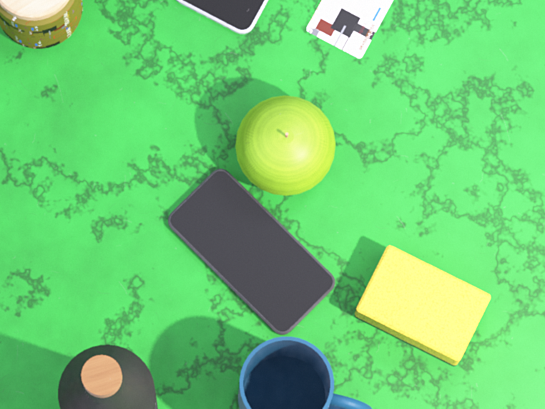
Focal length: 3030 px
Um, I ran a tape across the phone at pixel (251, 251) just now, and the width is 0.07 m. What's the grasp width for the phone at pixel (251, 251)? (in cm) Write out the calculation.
Actual span = 7.0 cm, as given
So the width is 7.0 cm.
